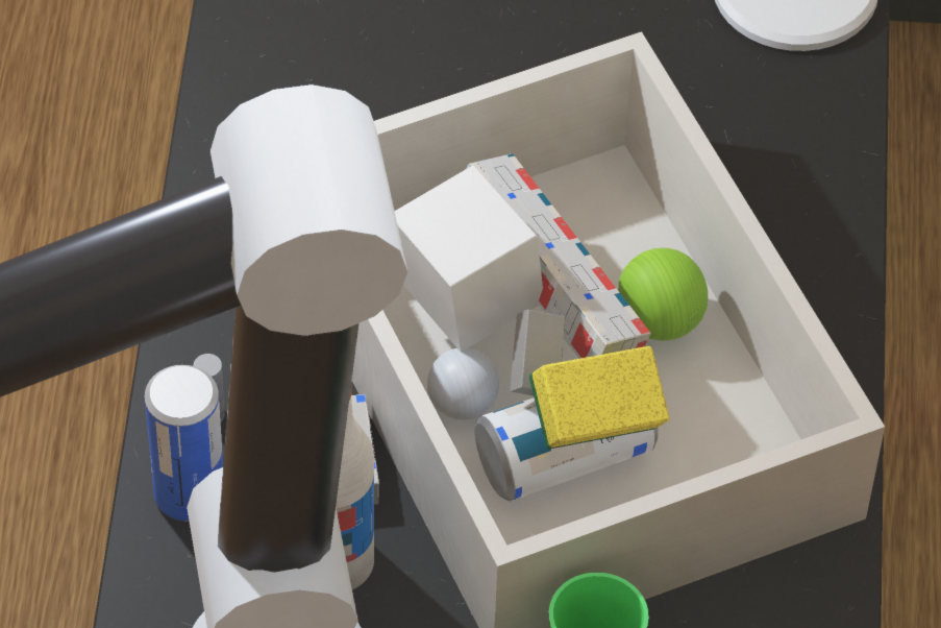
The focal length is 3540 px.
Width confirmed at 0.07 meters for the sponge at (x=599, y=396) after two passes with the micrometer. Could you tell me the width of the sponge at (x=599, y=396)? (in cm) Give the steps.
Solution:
Physical size = 7.0 cm (as stated)
So the width is 7.0 cm.
